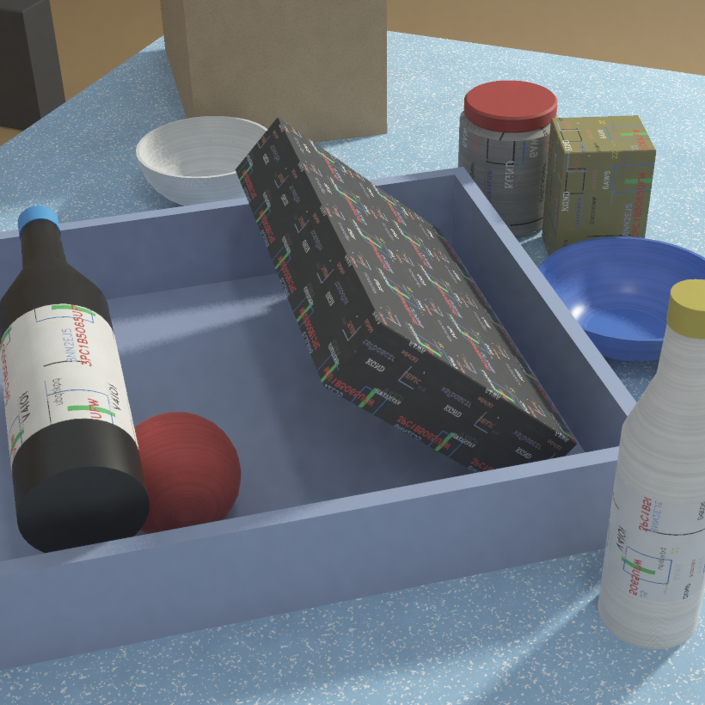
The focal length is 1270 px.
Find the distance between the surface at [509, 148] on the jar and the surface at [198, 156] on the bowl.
about 33.3 cm
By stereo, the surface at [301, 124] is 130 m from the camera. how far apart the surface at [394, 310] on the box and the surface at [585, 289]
about 31.4 cm
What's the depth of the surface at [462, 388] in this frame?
about 79.5 cm
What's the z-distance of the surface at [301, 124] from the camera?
About 130.8 cm, going by the photo. Is 130 m a typo?
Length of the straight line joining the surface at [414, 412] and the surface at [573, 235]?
about 34.9 cm
